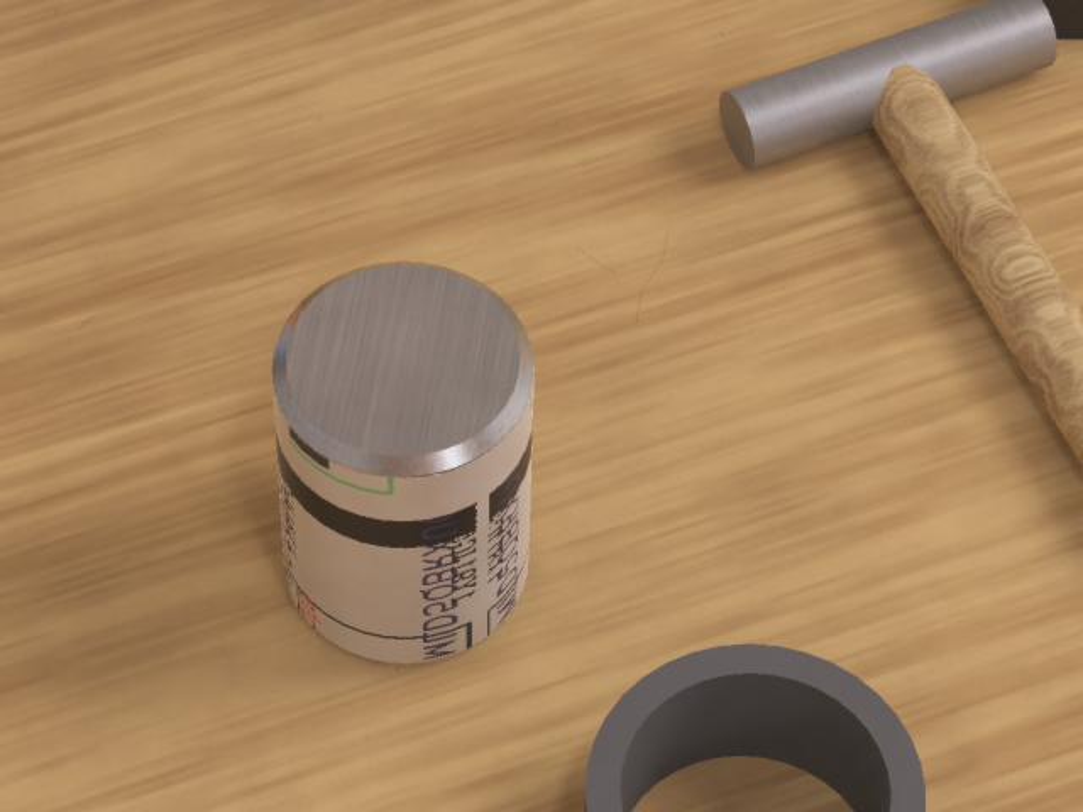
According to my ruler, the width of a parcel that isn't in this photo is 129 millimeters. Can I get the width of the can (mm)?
73
